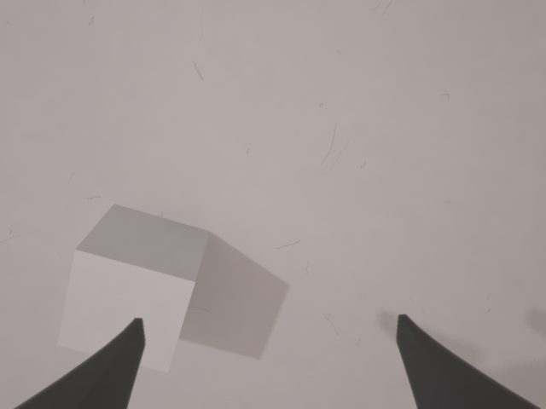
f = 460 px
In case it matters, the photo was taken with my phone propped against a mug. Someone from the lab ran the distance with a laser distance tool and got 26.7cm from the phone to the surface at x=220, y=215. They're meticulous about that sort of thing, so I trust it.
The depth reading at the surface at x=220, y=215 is 26.7cm.
